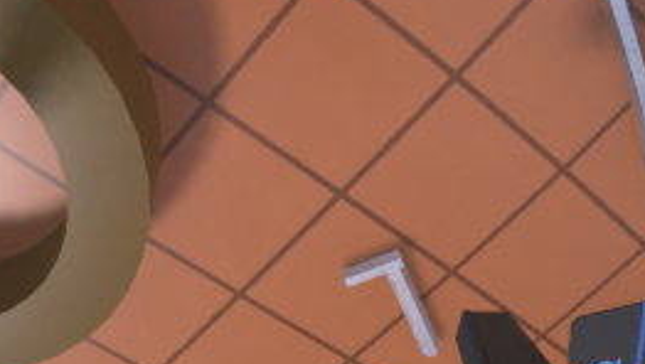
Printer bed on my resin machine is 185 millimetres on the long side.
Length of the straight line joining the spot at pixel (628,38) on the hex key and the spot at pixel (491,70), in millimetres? About 31 millimetres.
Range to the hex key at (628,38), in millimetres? About 161 millimetres.
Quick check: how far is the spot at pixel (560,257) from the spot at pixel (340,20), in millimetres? About 86 millimetres.
